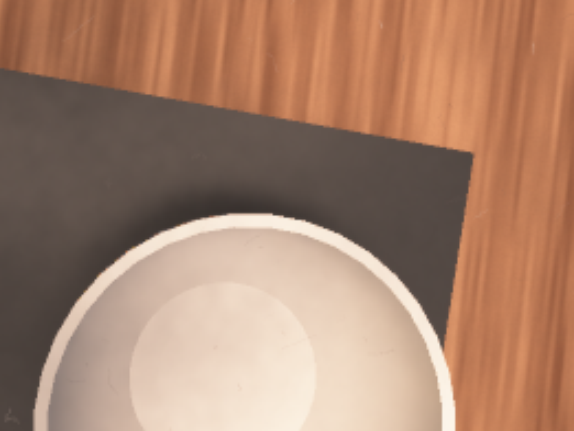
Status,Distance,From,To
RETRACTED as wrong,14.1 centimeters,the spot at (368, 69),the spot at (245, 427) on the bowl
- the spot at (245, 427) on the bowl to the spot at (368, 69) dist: 10.8 centimeters
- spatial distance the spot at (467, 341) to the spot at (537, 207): 4.5 centimeters
